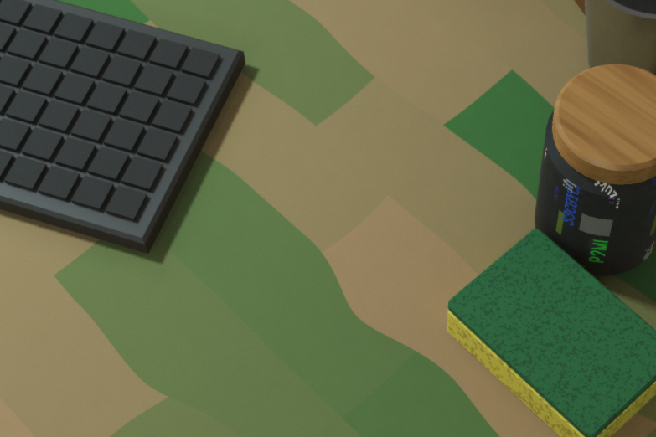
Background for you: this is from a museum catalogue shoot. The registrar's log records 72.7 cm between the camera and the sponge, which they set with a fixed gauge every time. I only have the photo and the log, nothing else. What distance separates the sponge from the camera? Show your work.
Depth ~ 72.7 cm, as given
No estimate is needed, so the answer is 72.7 cm.
